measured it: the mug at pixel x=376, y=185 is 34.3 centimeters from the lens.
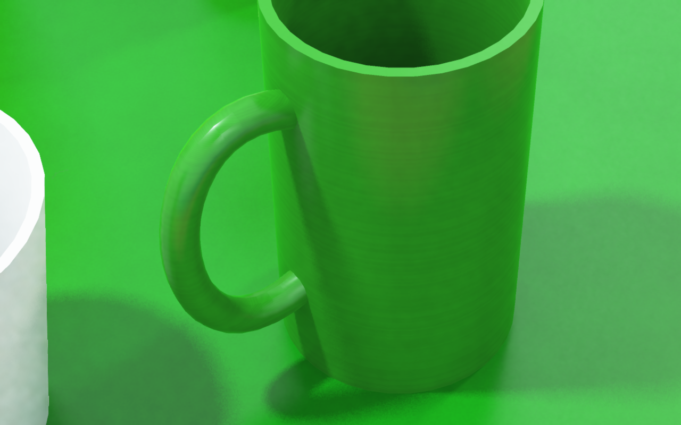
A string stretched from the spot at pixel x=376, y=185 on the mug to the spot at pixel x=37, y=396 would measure 10.8 centimeters.
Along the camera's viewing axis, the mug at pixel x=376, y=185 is 34.3 centimeters out.
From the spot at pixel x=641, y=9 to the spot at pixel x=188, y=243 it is 23.7 centimeters.
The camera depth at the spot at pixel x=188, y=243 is 34.6 centimeters.
